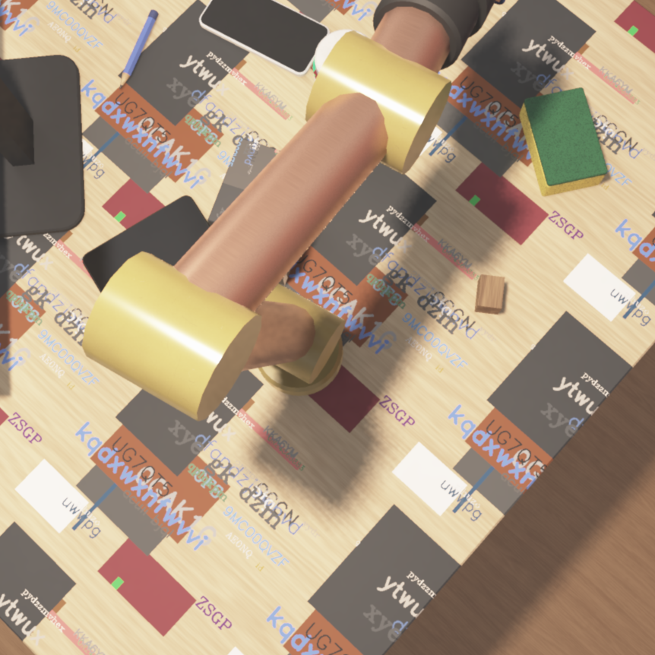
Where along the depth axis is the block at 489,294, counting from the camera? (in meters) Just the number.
1.034
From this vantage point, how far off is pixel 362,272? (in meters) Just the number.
1.075
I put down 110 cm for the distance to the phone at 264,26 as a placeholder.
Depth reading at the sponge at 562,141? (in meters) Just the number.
1.06
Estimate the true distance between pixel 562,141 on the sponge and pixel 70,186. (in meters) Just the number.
0.563
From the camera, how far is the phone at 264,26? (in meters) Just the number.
1.136
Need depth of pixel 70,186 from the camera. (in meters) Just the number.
1.098
